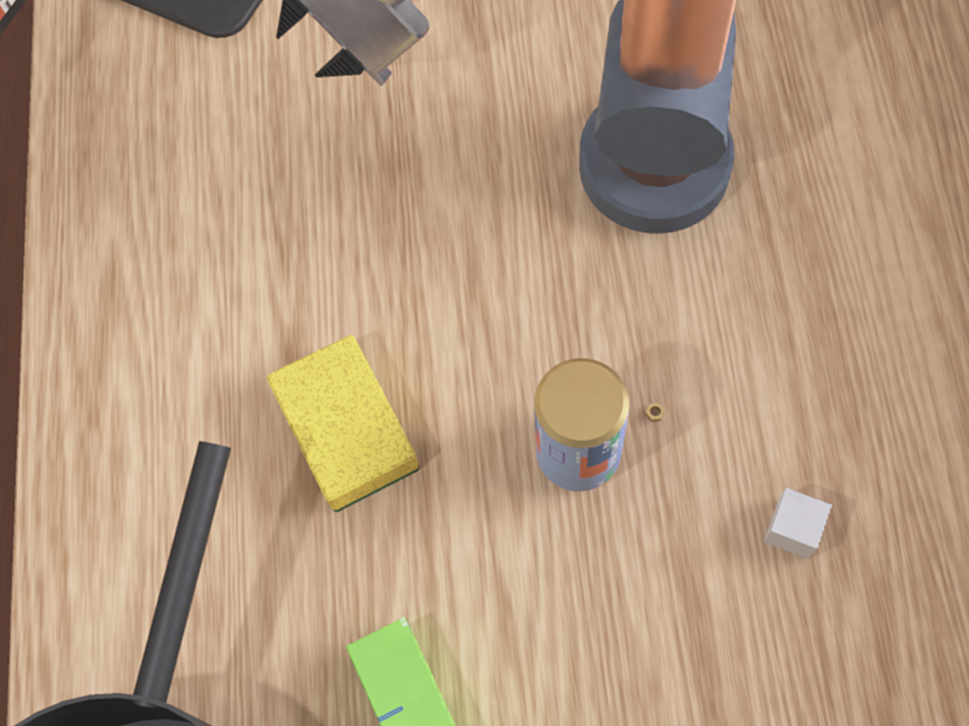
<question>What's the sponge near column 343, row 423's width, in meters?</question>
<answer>~0.073 m</answer>
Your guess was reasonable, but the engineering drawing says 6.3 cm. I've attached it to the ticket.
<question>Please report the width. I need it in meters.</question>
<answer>0.063 m</answer>
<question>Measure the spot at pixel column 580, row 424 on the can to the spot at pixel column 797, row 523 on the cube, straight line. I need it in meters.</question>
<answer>~0.163 m</answer>
